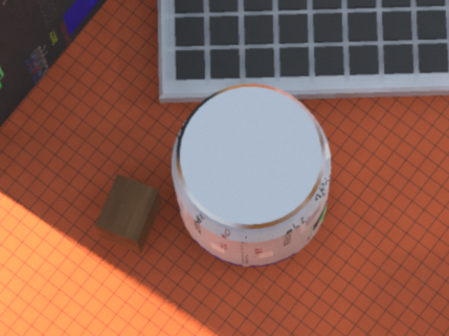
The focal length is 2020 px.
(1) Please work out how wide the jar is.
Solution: 8 cm
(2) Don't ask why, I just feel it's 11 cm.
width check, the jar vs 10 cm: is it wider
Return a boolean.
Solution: False
